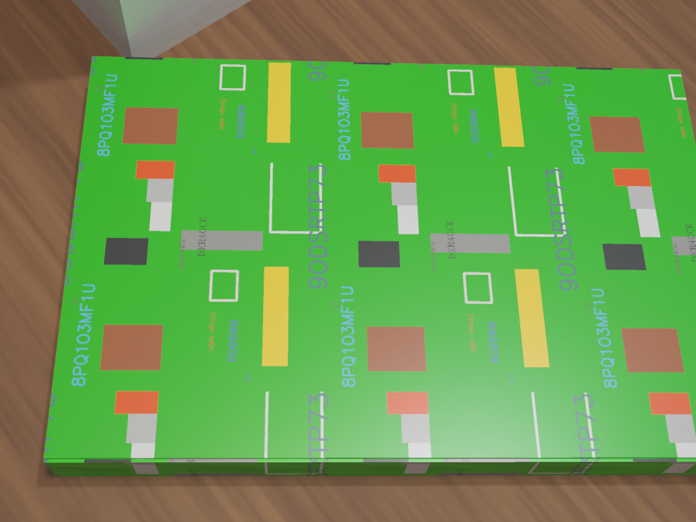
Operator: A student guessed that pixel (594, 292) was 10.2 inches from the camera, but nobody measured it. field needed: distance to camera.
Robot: 12.5 inches
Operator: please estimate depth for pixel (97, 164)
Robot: 12.9 inches
